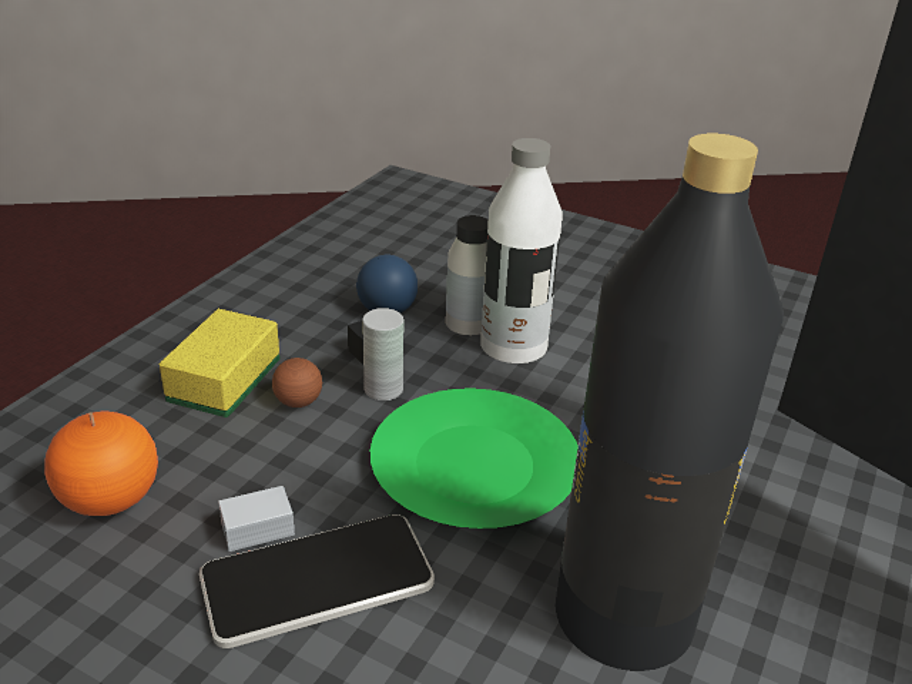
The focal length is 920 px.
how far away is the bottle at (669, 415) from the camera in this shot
0.439 m
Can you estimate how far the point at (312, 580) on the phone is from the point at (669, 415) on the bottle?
0.267 m
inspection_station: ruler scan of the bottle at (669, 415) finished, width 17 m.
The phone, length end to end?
0.139 m
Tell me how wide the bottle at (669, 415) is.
It looks closer to 0.084 m, so I'd double-check that 17 m.
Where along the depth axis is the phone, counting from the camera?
0.582 m
